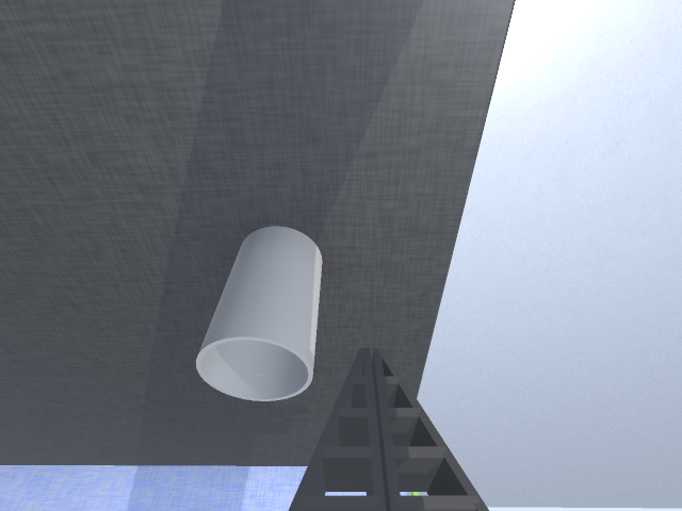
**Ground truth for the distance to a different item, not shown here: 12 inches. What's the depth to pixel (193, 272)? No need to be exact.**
12 inches.

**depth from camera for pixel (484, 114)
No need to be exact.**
9 inches.

